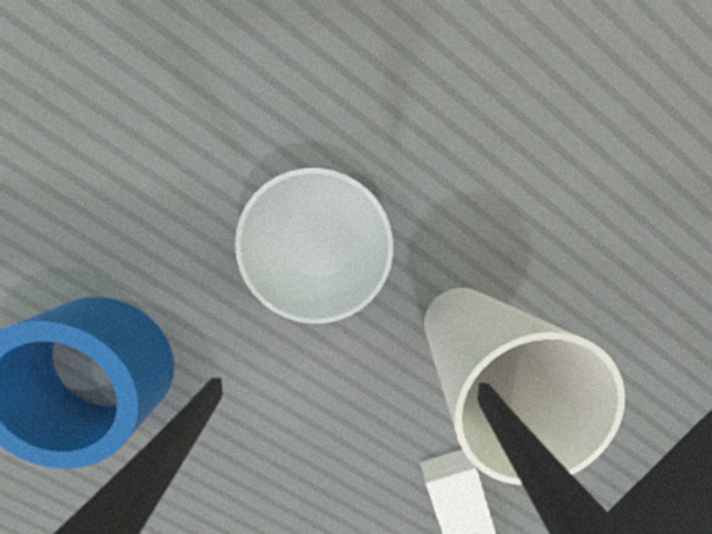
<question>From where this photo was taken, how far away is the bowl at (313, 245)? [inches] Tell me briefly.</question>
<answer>The range from the camera to the bowl at (313, 245) is 9.6 in.</answer>
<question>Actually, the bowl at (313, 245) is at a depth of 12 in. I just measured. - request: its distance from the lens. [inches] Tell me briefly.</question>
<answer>Relative to the camera, the bowl at (313, 245) sits at a depth of 12 in.</answer>
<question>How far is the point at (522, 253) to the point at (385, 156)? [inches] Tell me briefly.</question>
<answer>Measured in 3D, the distance from the point at (522, 253) to the point at (385, 156) is 6 in.</answer>
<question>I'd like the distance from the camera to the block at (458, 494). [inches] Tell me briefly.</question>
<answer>Along the camera's viewing axis, the block at (458, 494) is 13.3 in out.</answer>
